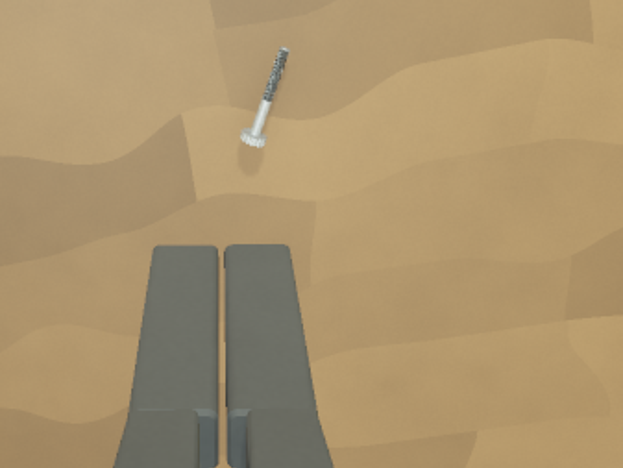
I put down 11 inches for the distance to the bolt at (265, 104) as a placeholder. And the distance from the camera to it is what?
about 8 inches
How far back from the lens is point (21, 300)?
about 9 inches
